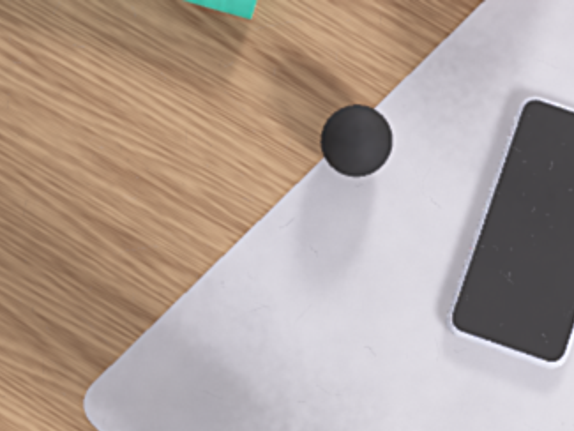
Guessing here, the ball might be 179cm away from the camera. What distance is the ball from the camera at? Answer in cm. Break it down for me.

Actual size ≈ 3.9 cm
Edges: (320, 140), (392, 140)
Size in the image = 392 - 320 = 72 px
Focal length ≈ 2720 px
Depth = focal length · actual size / size in the image = 2720 · 3.9 / 72 = 147.3 cm
